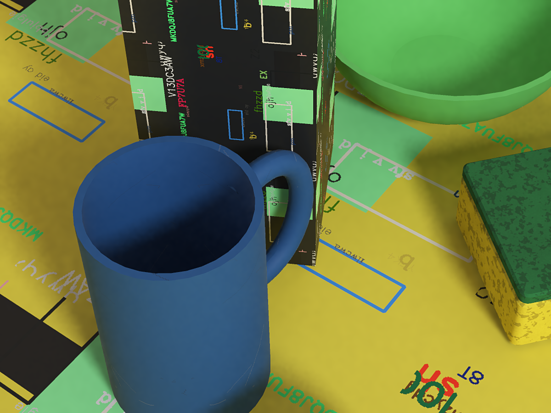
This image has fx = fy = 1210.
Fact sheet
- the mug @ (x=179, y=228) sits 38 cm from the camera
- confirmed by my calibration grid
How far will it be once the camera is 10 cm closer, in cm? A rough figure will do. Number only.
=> 28
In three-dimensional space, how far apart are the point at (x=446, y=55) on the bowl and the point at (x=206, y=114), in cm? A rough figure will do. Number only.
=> 15
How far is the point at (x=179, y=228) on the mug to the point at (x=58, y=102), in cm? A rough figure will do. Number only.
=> 12
